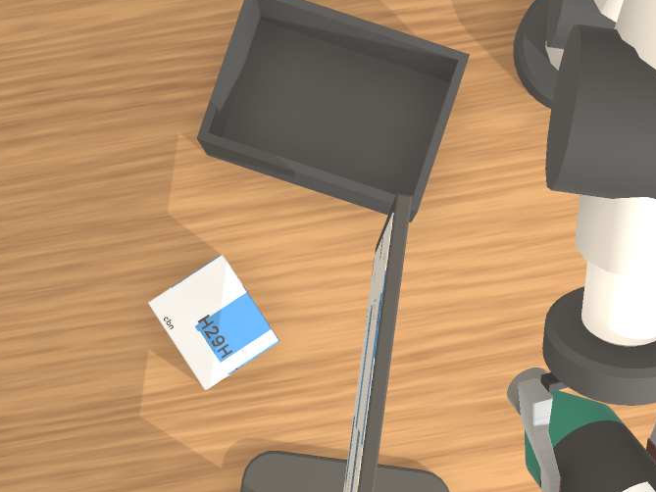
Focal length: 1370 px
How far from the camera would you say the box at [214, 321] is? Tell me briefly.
Estimated at 1092 millimetres.
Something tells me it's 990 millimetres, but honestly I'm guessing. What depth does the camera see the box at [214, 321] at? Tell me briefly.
Maybe 1092 millimetres.
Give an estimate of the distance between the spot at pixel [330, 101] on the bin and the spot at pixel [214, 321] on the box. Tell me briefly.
Somewhere around 205 millimetres.
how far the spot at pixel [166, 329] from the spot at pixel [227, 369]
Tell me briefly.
Just about 58 millimetres.
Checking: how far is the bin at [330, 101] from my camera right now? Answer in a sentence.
It's about 1129 millimetres away.
